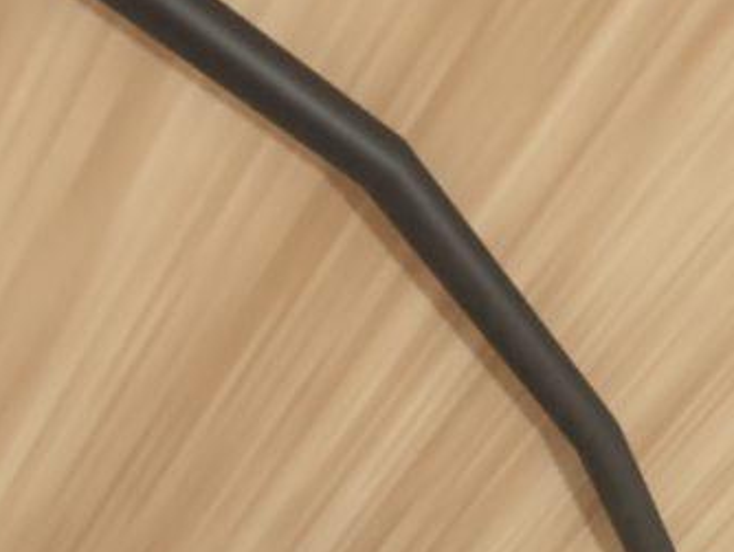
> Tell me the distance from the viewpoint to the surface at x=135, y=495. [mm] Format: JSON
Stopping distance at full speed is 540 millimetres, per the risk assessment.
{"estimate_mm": 96}
